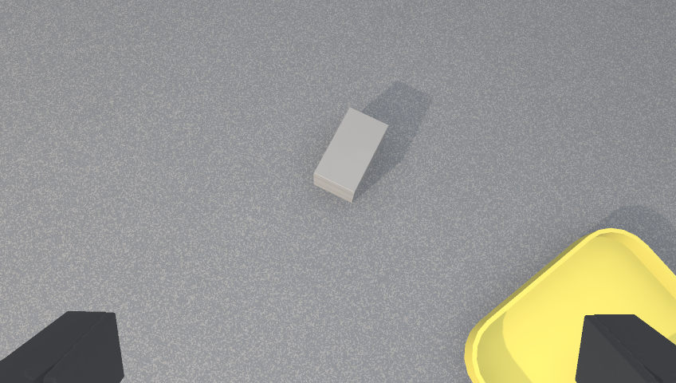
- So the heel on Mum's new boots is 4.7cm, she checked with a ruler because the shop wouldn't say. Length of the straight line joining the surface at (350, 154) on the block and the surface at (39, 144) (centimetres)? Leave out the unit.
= 25.7
